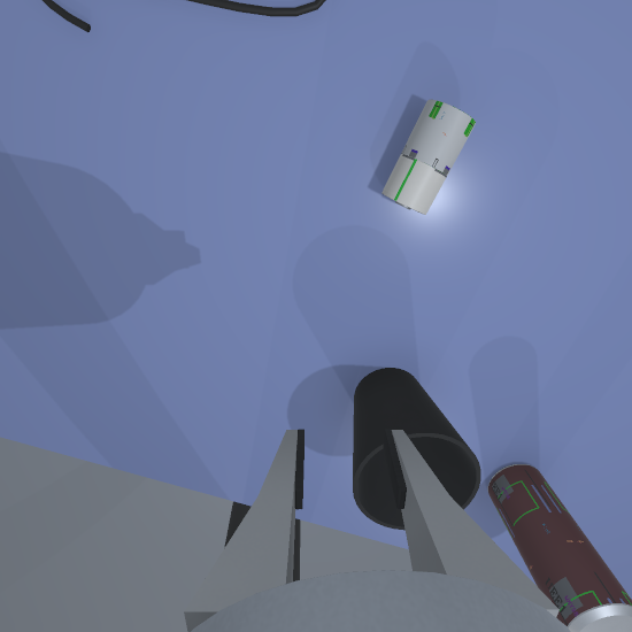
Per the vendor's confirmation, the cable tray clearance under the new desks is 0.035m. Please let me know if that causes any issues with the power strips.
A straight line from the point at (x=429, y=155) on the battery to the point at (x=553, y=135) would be 0.099m long.
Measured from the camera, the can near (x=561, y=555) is 0.3m away.
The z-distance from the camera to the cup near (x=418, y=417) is 0.261m.
